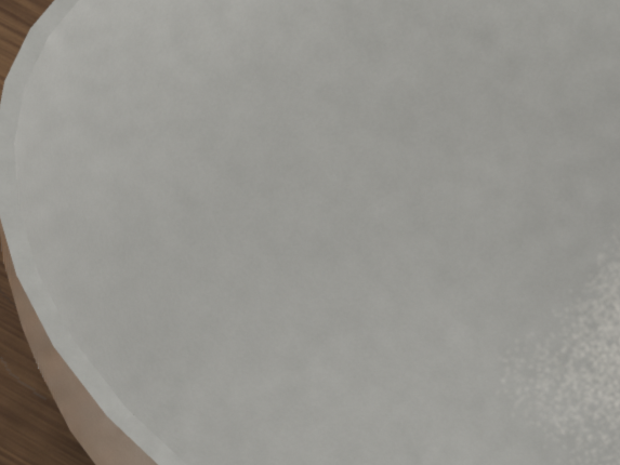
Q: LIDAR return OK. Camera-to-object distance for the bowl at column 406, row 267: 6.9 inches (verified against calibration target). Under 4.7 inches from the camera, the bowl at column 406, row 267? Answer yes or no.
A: no
